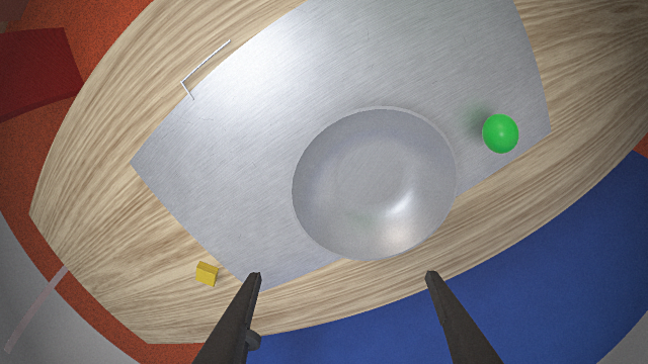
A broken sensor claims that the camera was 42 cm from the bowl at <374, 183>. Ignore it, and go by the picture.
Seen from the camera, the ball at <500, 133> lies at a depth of 21 cm.
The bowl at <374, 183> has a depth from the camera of 28 cm.
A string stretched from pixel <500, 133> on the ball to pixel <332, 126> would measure 18 cm.
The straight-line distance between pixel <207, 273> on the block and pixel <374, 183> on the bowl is 28 cm.
